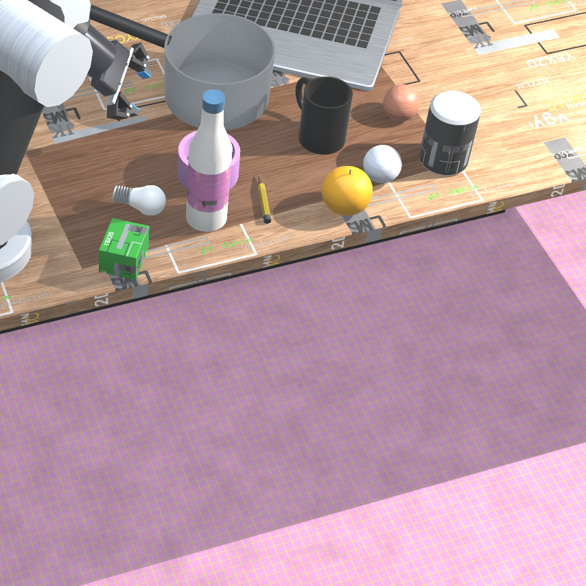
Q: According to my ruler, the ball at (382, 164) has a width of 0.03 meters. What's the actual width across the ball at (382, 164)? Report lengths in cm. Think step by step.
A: True span = 3.0 cm (from the question)
There's nothing to calculate: the width is 3.0 cm.
